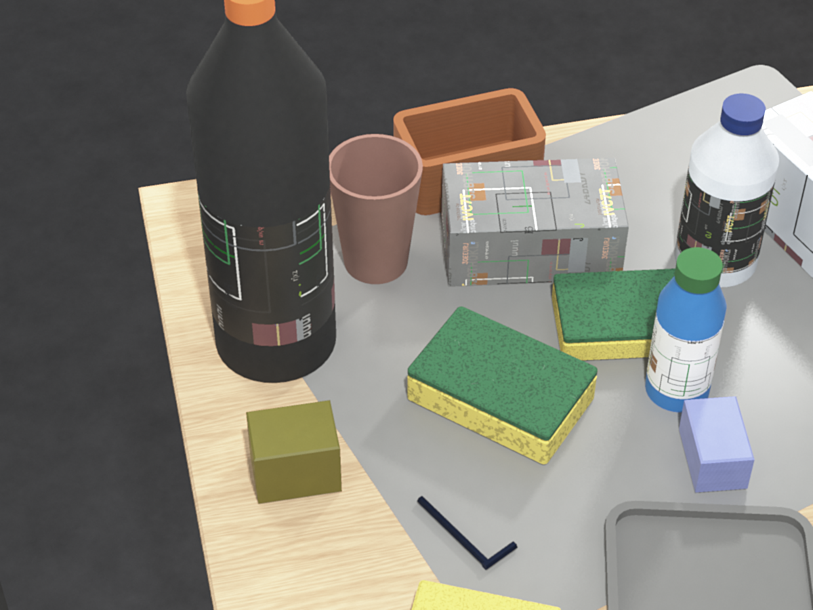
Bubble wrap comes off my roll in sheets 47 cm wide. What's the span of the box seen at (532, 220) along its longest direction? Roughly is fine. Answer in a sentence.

I make the box seen at (532, 220) about 13 cm.

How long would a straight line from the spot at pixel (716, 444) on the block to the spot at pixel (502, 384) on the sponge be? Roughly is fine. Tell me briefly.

Around 15 cm.

